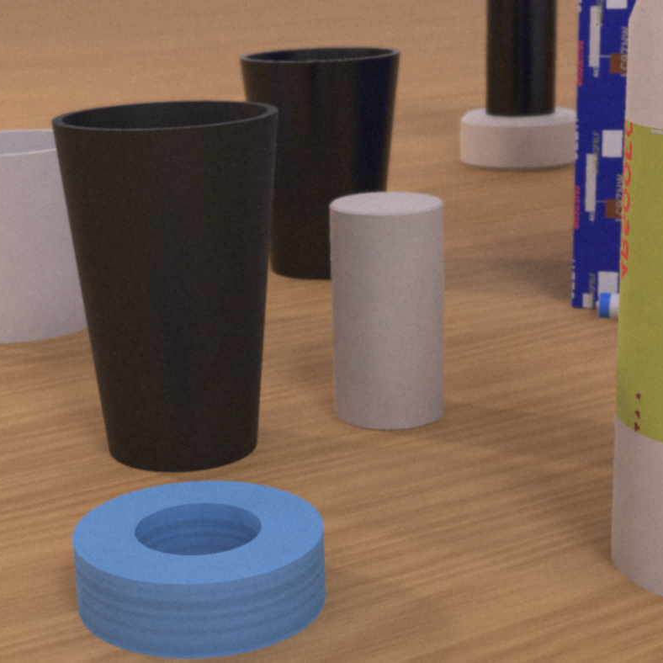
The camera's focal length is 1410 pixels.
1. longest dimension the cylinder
That's around 3.1 inches.
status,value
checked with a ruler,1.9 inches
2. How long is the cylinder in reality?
1.9 inches.
